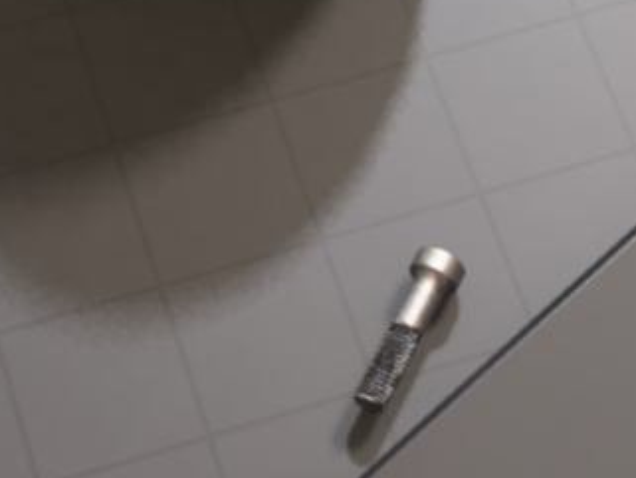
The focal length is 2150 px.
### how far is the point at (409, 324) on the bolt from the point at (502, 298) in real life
It's about 0.7 inches.

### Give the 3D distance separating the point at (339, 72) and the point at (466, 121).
Just about 0.8 inches.

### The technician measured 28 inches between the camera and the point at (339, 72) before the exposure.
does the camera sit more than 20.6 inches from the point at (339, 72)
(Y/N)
Y.

